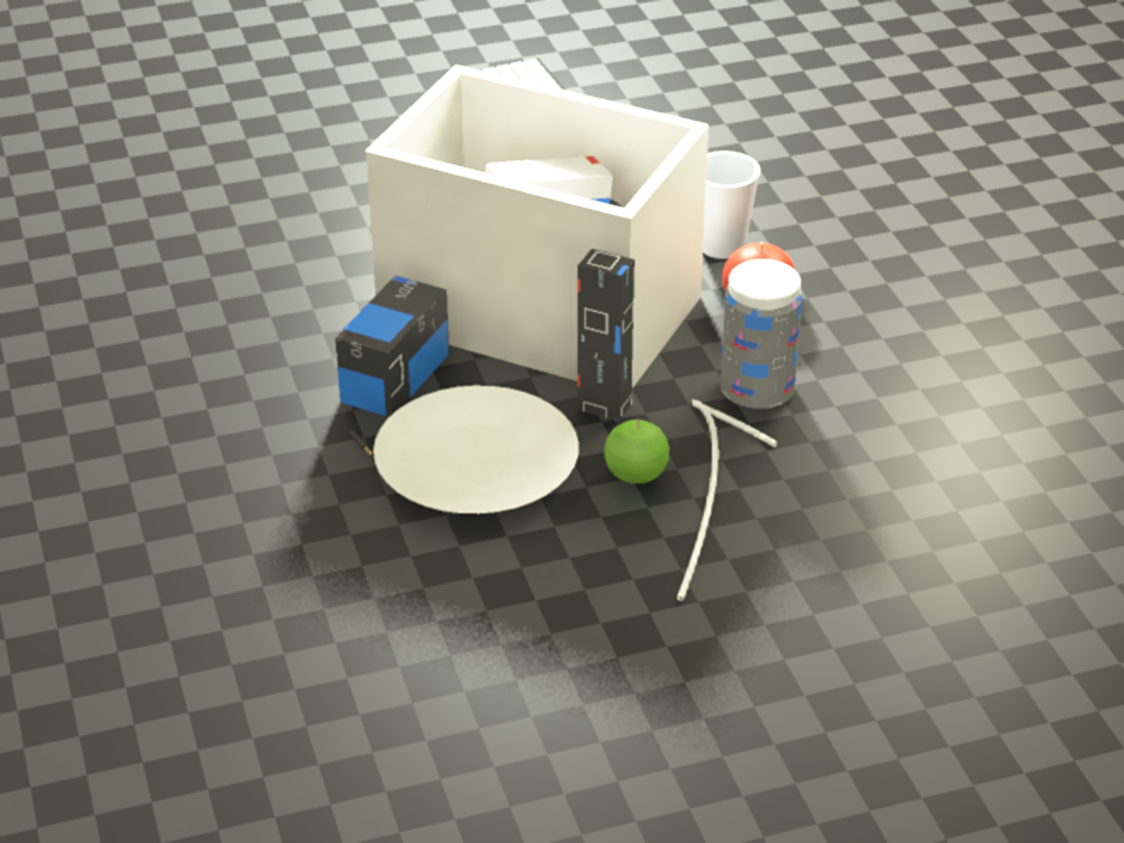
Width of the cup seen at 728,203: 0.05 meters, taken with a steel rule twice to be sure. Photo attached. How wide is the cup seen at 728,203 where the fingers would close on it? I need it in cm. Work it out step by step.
Actual size = 5.0 cm (given)
No estimate is needed, so the answer is 5.0 cm.
